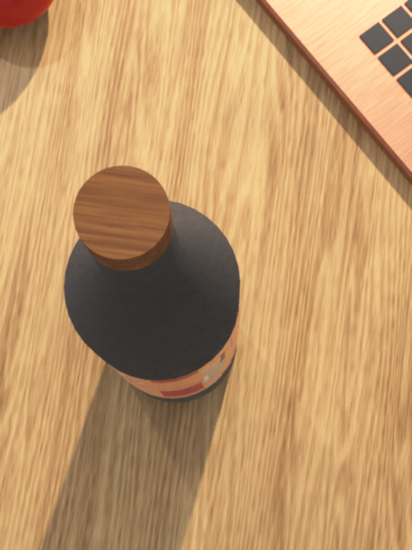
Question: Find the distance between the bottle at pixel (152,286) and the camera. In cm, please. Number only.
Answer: 33

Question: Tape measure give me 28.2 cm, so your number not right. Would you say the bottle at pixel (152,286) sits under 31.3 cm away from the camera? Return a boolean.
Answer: True

